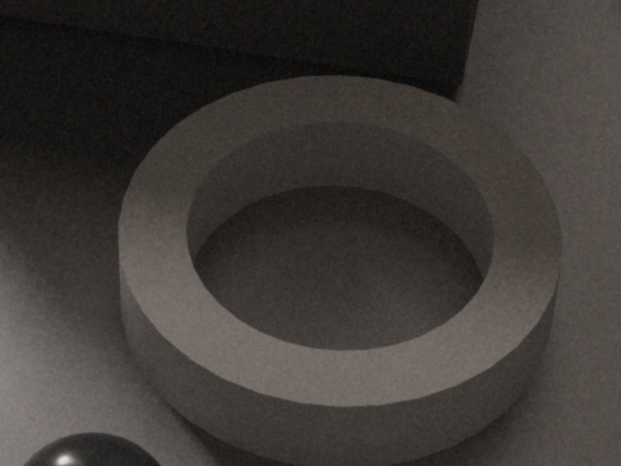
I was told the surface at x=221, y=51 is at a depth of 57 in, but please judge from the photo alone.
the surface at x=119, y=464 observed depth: 23.1 in.
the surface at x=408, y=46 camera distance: 28.1 in.
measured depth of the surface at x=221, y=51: 28.7 in.
